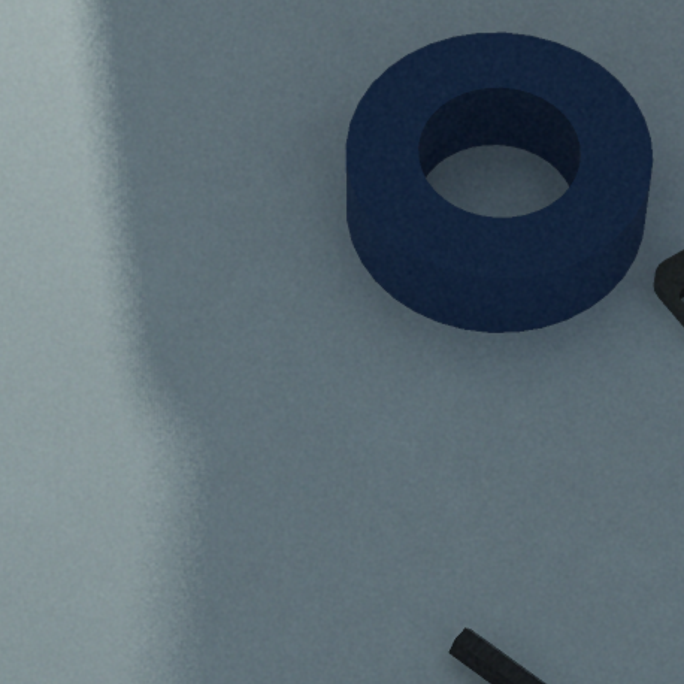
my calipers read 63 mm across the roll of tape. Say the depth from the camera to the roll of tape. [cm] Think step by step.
Physical size = 6.3 cm (as stated)
Edge pixels: (347, 182), (650, 182)
Size in pixels = 650 - 347 = 303 px
Focal length ≈ 2980 px
Distance from the camera = focal length × physical size / size in pixels = 2980 × 6.3 / 303 = 62.0 cm
